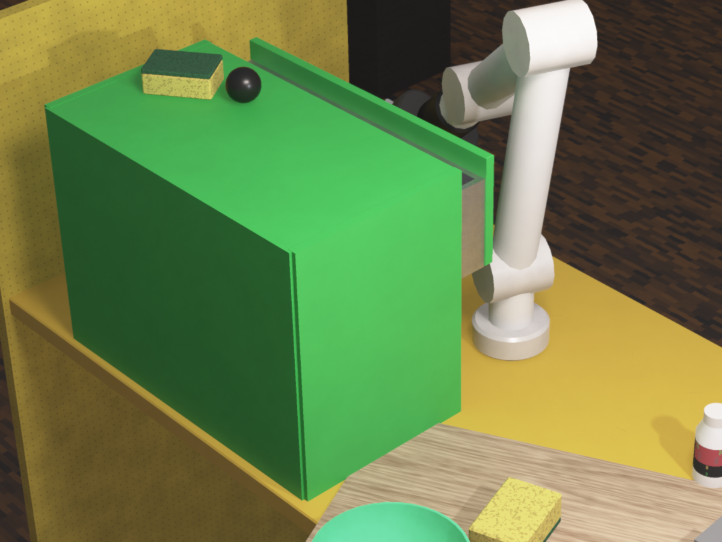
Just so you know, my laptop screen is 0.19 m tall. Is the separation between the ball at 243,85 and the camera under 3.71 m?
yes
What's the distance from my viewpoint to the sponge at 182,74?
2.37 m
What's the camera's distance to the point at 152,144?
2.3 m
